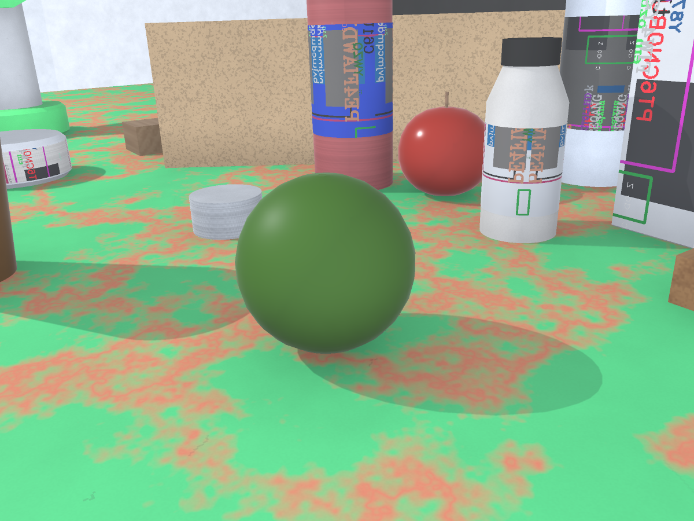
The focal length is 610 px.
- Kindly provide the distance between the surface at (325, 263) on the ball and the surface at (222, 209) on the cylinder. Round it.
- 7 inches
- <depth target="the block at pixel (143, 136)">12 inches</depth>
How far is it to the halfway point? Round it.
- 6 inches
